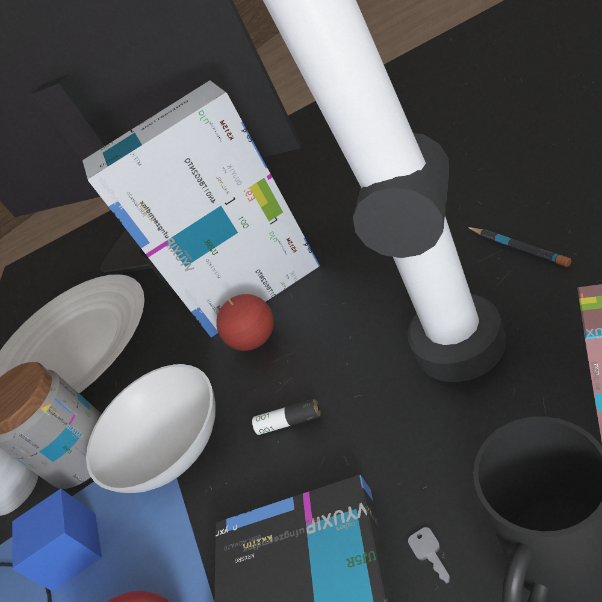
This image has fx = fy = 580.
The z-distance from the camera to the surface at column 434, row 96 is 90.3 cm.
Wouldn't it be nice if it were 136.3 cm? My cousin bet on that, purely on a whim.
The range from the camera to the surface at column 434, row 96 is 90.3 cm.
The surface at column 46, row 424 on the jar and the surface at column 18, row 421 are 2.5 cm apart.
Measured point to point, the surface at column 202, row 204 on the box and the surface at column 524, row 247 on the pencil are 33.7 cm apart.
